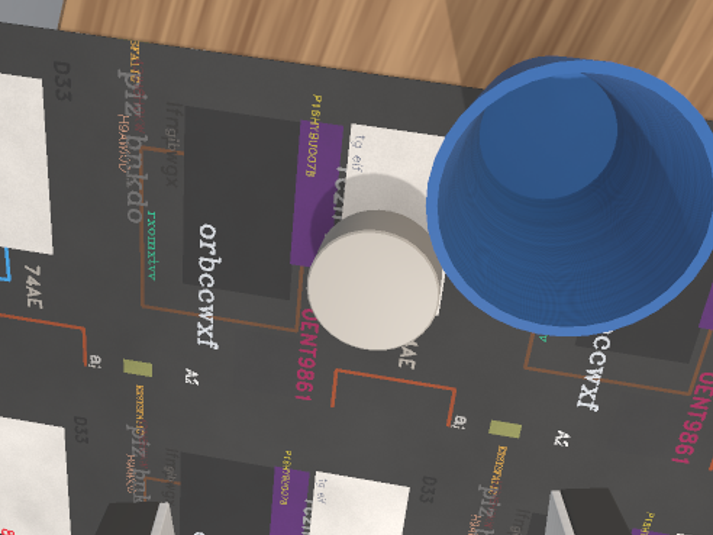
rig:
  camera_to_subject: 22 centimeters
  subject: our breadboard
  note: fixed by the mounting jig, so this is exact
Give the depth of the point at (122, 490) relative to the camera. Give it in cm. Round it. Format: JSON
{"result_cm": 36}

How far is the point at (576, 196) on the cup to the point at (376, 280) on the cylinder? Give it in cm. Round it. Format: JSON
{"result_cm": 8}

